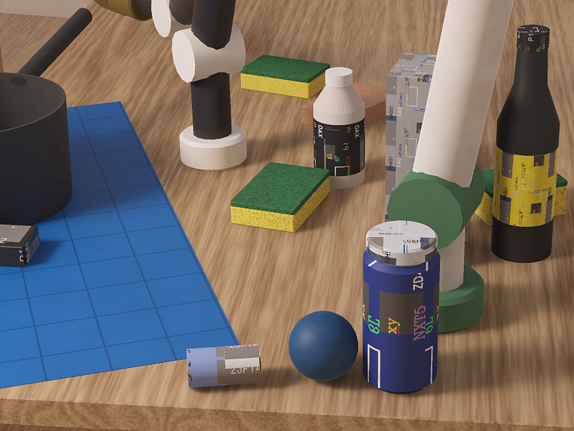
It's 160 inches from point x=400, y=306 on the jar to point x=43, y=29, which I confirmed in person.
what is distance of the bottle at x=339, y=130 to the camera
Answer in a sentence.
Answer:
It's 60.4 inches away.
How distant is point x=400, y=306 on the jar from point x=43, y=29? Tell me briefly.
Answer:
Straight line: 160 inches.
